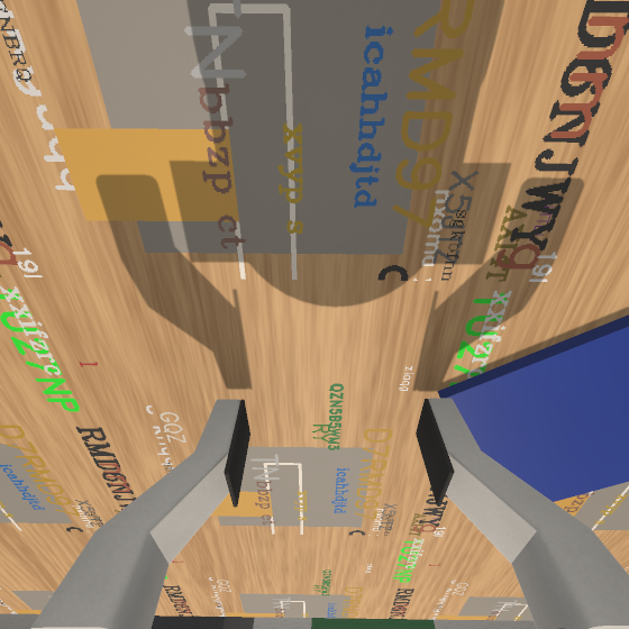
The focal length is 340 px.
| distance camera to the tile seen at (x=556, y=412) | 140 millimetres |
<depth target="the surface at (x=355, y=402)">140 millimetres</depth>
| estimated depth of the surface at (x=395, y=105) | 85 millimetres |
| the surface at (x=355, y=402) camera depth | 140 millimetres |
